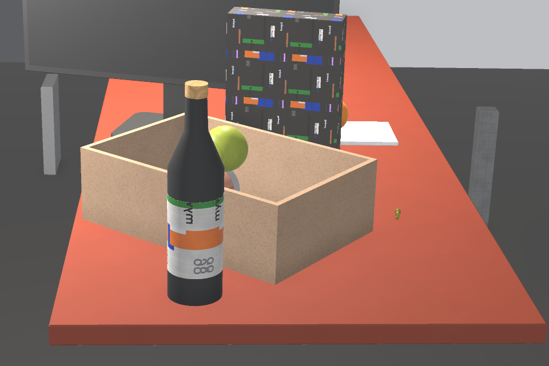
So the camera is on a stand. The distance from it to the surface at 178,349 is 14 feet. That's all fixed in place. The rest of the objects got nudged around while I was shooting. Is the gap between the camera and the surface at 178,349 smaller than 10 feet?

no

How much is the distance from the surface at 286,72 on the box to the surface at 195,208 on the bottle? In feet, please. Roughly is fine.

2

